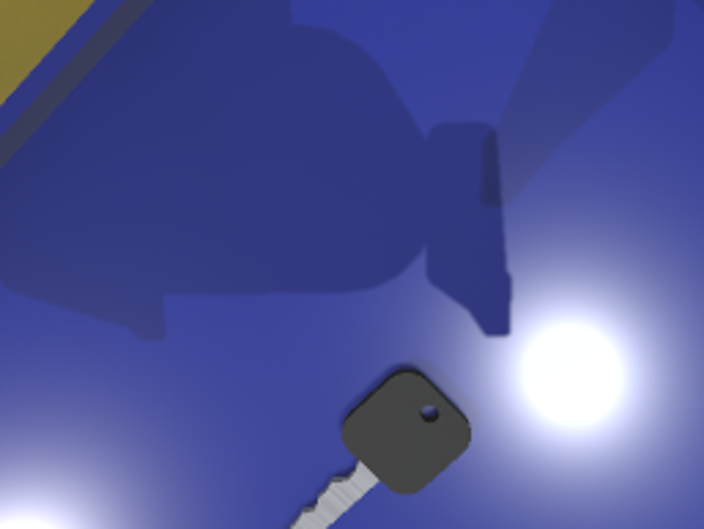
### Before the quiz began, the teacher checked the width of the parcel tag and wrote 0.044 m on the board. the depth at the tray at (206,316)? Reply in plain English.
It's 0.199 m away.

